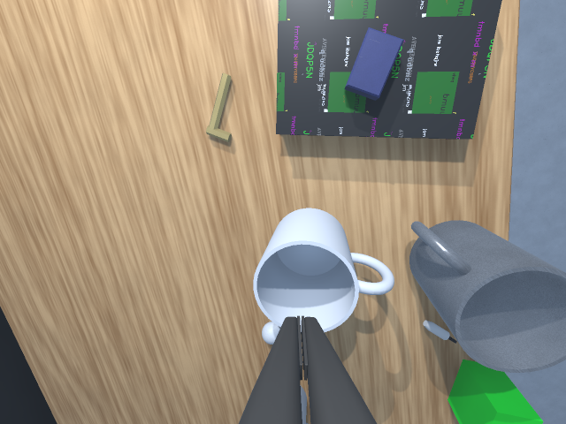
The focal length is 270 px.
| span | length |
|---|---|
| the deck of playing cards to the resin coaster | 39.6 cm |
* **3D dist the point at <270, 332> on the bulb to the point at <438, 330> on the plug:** 18.9 cm.
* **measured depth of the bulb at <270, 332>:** 31.2 cm.
